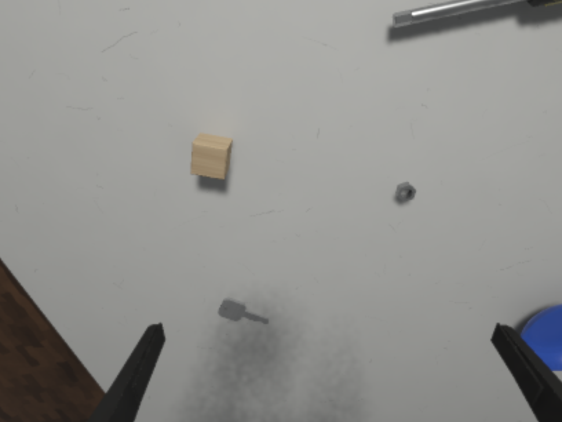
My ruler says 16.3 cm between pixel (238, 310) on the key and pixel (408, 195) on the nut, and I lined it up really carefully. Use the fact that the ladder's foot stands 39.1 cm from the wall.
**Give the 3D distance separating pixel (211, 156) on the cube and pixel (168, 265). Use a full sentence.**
Going straight from pixel (211, 156) on the cube to pixel (168, 265) covers 11 cm.

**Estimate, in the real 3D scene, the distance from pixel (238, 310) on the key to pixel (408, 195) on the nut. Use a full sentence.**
Taking depth into account, pixel (238, 310) on the key and pixel (408, 195) on the nut are 16.3 cm apart.

